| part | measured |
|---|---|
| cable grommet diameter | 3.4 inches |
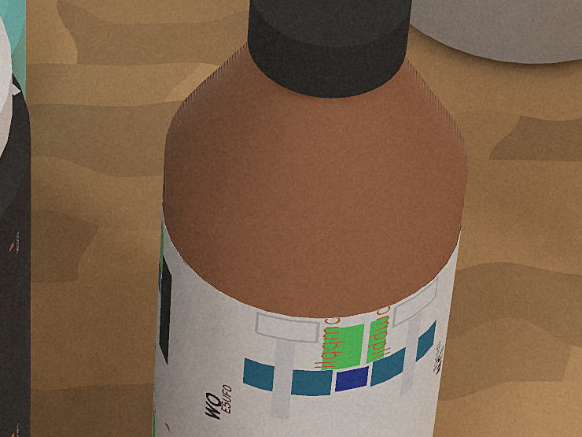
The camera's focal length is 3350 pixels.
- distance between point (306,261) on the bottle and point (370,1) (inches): 2
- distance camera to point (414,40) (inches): 32.3
